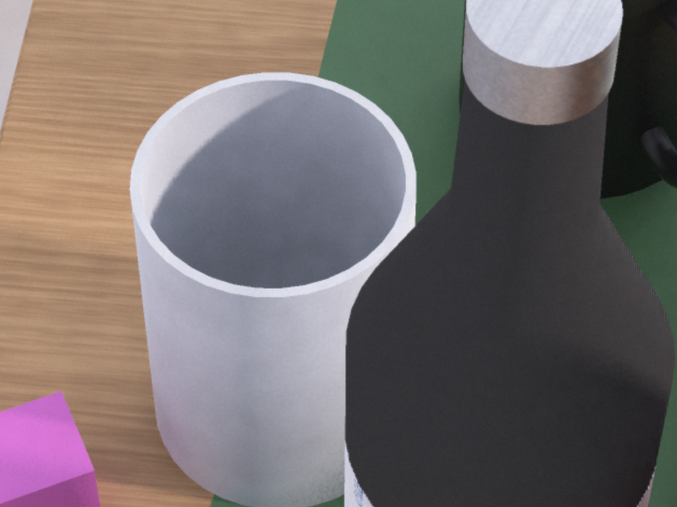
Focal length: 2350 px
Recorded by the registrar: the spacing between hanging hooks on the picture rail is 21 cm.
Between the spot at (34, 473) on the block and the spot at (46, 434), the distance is 1.4 cm.
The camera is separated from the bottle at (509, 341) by 50.1 cm.
